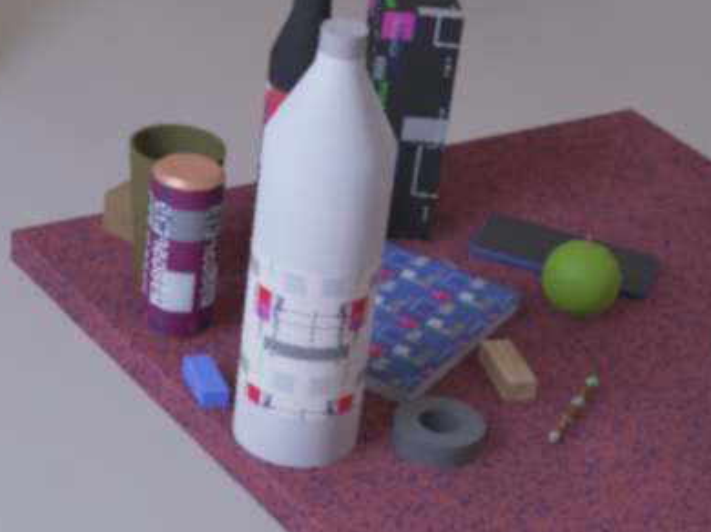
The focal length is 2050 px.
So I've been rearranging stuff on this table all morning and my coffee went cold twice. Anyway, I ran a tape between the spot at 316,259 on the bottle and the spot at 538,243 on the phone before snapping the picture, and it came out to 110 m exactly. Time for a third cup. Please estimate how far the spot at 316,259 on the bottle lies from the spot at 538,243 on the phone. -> 110 m can't be right. It looks like about 0.44 m.
